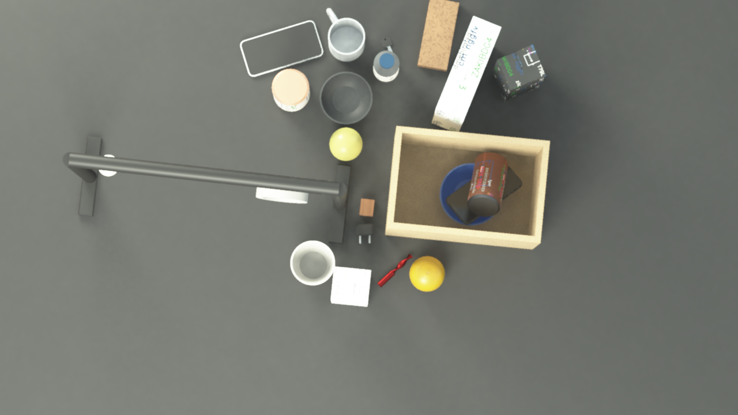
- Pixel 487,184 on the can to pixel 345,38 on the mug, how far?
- 0.45 m
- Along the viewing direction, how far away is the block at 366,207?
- 5.2 m
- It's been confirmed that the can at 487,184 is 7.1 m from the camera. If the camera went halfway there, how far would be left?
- 3.55 m
